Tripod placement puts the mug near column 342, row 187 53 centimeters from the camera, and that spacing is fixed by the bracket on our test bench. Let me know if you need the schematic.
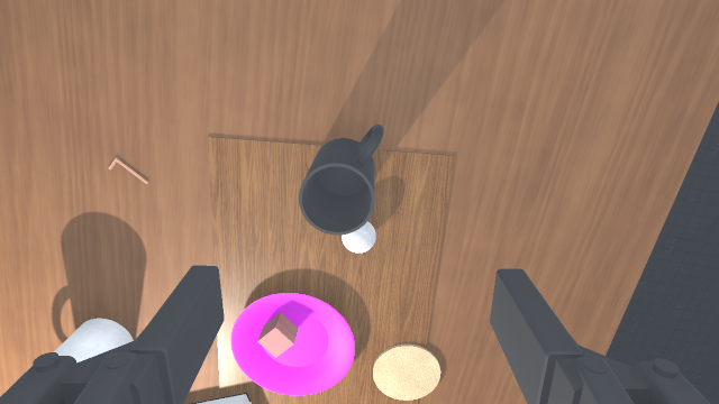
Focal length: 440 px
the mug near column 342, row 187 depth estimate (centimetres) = 53
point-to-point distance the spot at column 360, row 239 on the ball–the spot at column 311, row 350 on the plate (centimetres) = 20.6
